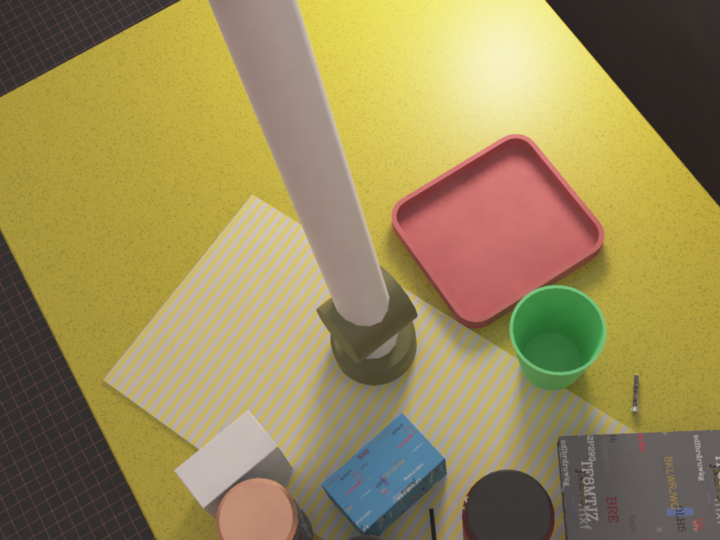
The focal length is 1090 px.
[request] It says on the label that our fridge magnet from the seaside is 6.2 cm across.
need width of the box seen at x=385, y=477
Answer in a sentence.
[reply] My estimate is 10.4 cm.
